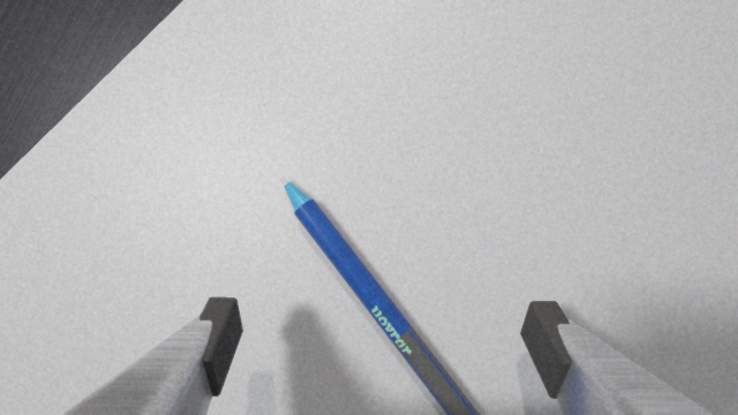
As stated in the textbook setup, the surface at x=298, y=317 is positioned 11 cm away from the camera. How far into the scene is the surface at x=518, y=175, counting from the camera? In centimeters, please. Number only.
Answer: 10.8
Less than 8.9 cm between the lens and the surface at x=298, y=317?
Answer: No.
